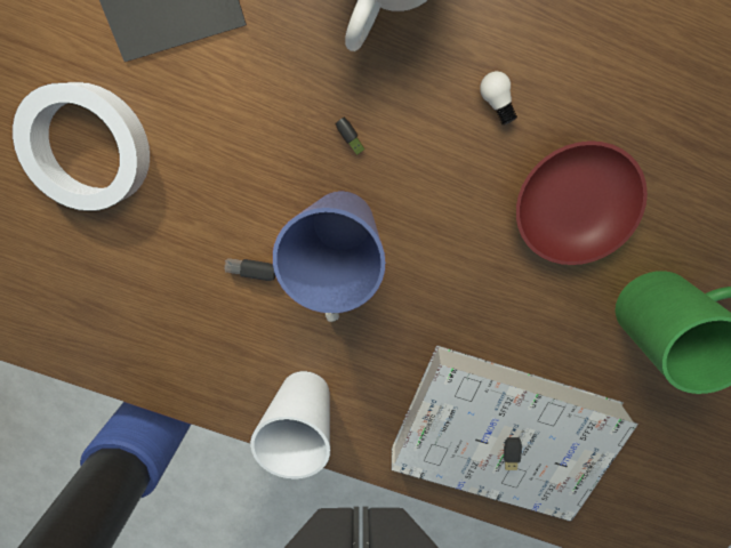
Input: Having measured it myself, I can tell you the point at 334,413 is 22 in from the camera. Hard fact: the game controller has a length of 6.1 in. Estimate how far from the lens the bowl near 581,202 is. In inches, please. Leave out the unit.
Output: 17.5
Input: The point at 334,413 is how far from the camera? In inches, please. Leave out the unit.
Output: 22
